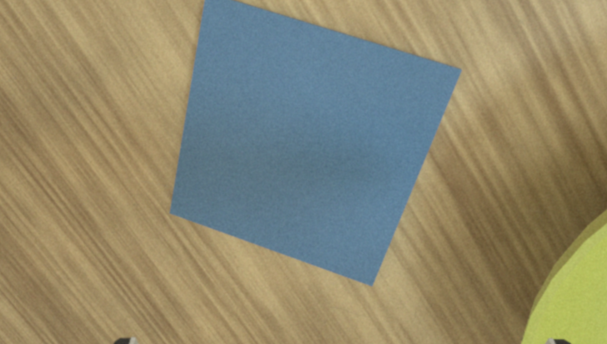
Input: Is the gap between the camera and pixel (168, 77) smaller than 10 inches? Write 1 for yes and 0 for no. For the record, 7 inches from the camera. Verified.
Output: 1
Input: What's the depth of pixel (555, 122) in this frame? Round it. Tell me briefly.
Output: The depth is 6 inches.
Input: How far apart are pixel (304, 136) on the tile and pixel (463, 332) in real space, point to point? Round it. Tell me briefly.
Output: It comes to 4 inches.
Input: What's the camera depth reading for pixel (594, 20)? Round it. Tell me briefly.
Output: Depth: 6 inches.
